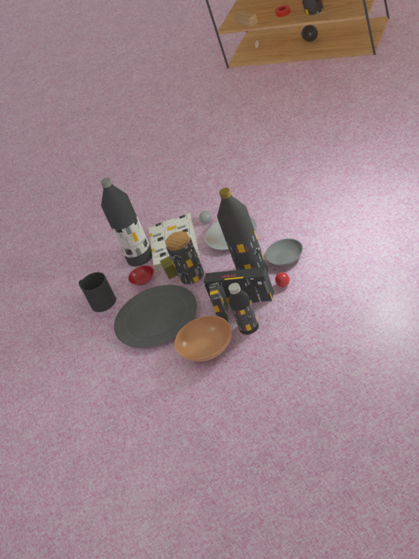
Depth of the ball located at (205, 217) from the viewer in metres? Its depth is about 2.94 meters.
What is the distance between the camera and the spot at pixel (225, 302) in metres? I'd estimate 2.62 meters.
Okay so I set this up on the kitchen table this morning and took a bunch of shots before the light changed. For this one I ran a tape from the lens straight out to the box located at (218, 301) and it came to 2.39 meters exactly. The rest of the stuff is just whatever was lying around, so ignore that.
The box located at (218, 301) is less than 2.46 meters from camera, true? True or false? true
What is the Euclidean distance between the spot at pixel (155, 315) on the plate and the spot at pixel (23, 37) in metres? 2.26 meters
